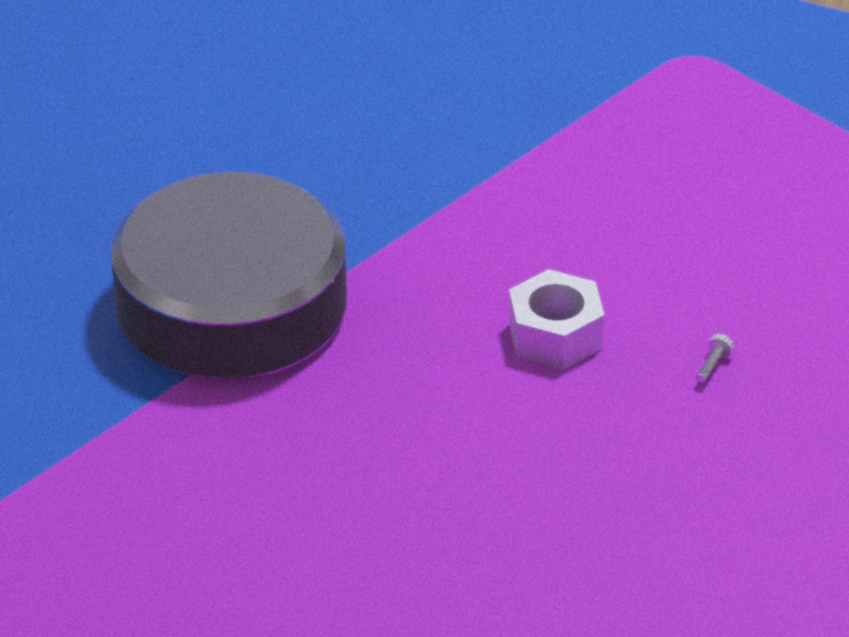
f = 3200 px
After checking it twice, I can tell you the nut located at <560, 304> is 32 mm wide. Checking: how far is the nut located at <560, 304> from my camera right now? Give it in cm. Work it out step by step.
True size = 3.2 cm, as given
Opposite edges: (509, 319), (603, 319)
Apparent size = 603 − 509 = 94 px
Depth = focal length × true size / apparent size = 3200 × 3.2 / 94 = 108.9 cm
